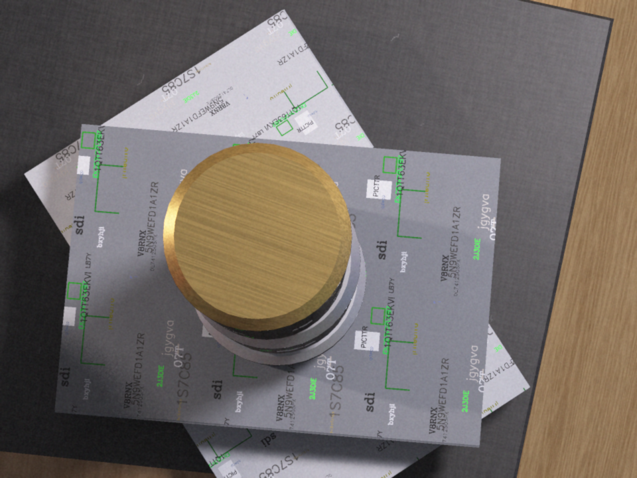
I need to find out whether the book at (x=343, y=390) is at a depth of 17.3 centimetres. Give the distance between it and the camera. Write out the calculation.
Actual size ~ 14.4 cm
Edge pixels: (266, 430), (290, 141)
Apparent size = sqrt((290 - 266)**2 + (430 - 141)**2) = 290 px
Focal length ~ 1770 px
Distance from the camera = focal length * actual size / apparent size = 1770 * 14.4 / 290 = 87.9 cm
